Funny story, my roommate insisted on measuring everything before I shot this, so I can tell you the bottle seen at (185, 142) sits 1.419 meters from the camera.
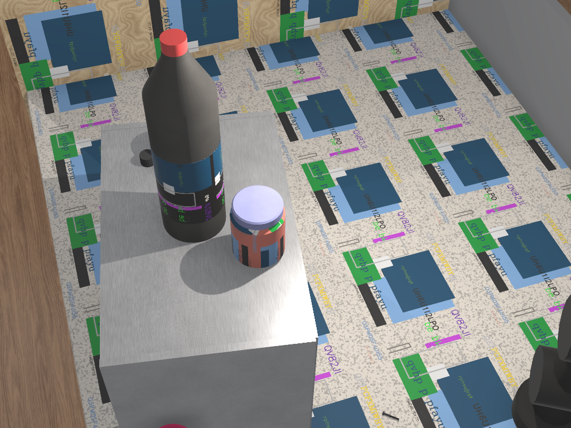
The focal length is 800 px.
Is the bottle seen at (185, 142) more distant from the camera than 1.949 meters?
No.
